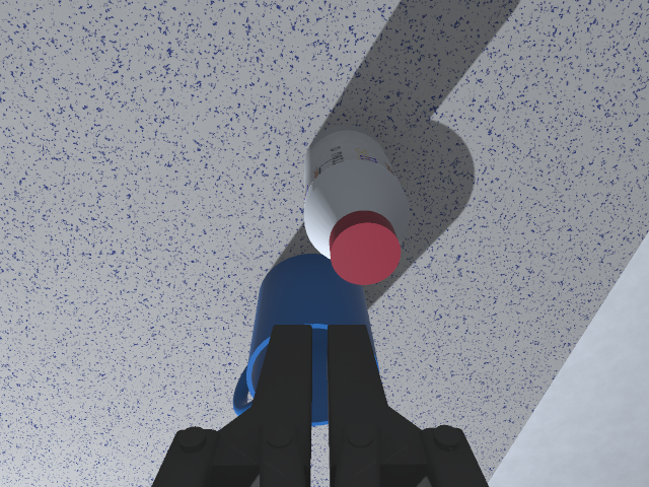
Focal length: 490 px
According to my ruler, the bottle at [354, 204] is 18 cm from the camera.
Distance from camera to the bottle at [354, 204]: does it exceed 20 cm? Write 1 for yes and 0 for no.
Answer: 0
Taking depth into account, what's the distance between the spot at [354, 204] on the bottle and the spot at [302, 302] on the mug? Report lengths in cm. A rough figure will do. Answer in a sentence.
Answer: I get 8 cm.
